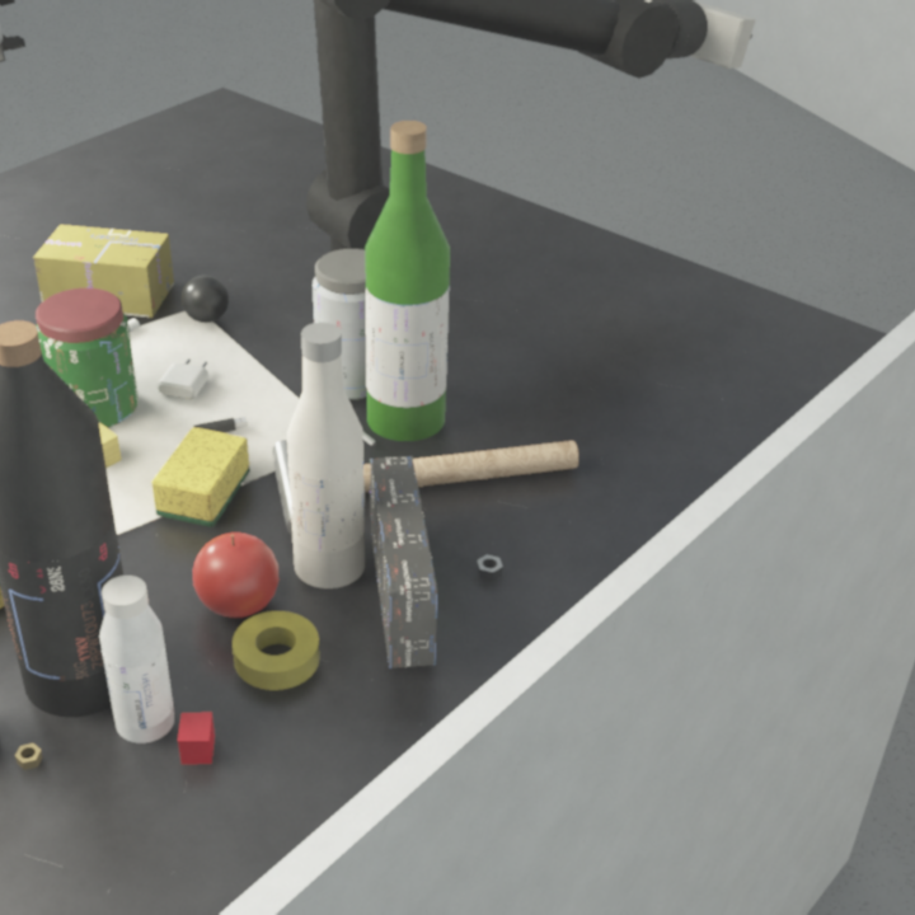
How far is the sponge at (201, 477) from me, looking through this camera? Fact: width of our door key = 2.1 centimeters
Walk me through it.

Actual span ≈ 6.6 cm
Opposite edges: (171, 456), (232, 497)
Span in pixels = √((232 - 171)² + (497 - 456)²) = 73 px
Focal length ≈ 1340 px
Distance from the camera = focal length × actual span / span in pixels = 1340 × 6.6 / 73 = 121.2 cm
